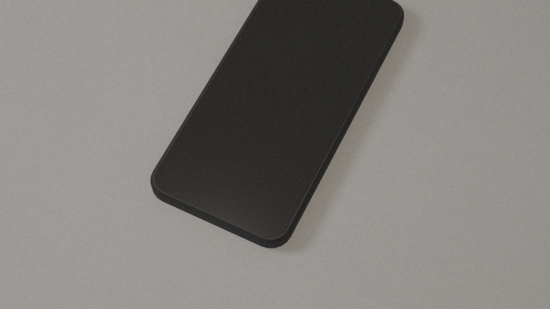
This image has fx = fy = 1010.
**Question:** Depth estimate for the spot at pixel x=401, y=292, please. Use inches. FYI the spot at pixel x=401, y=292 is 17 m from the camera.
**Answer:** I think there's been a mix-up: it looks like 17.4 in, not 17 m.

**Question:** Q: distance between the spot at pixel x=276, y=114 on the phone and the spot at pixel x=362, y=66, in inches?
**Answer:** 1.9 in

